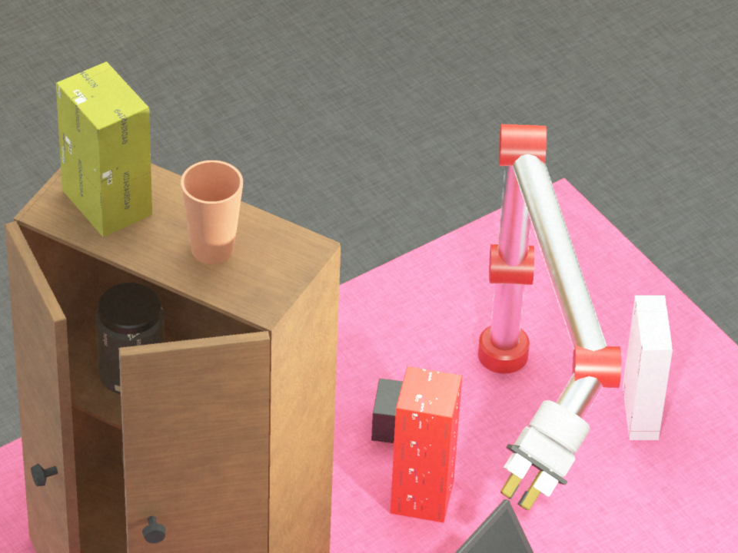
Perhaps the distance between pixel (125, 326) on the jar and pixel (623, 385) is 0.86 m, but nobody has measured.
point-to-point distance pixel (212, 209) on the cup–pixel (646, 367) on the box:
0.8 m
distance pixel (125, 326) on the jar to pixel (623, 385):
0.81 m
